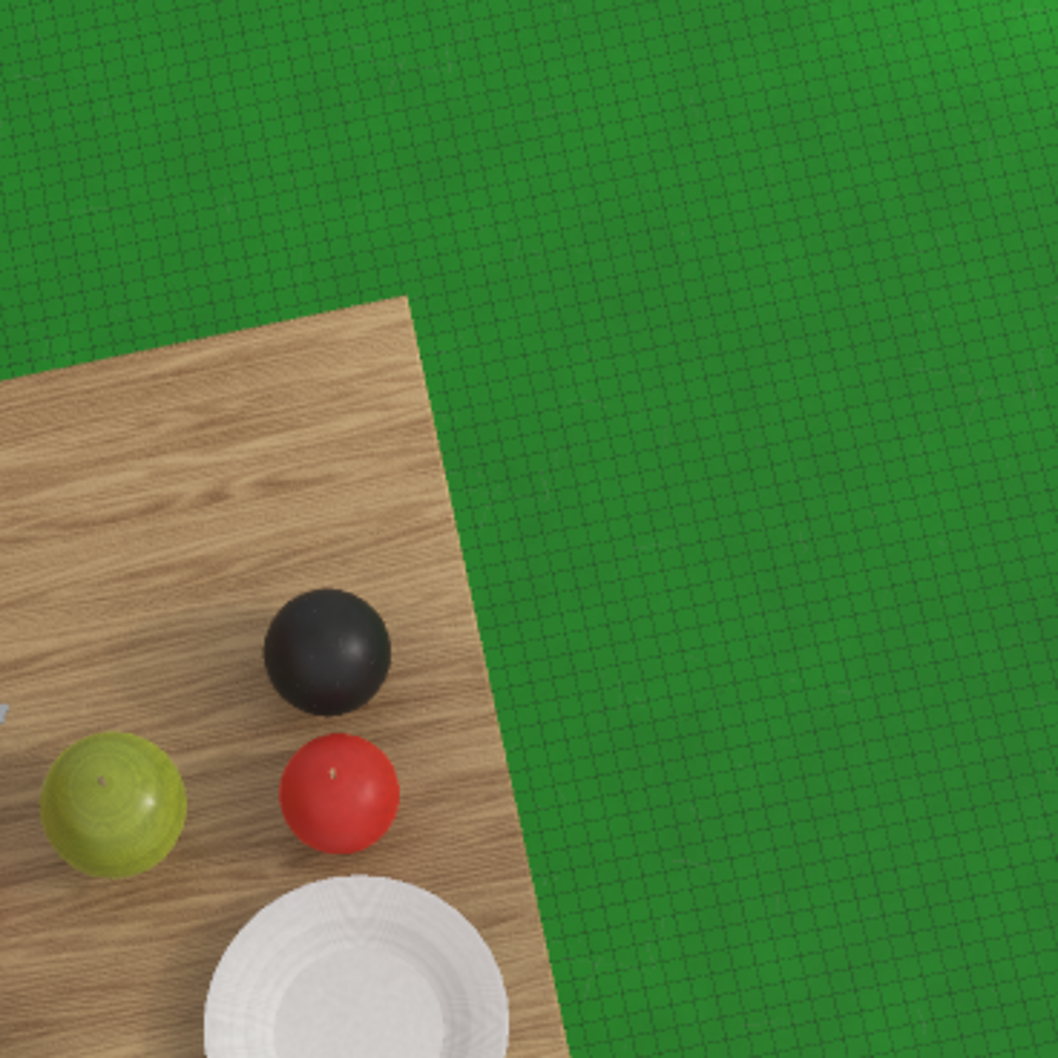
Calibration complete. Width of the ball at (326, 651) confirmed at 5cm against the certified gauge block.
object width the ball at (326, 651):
5cm
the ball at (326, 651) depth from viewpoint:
165cm
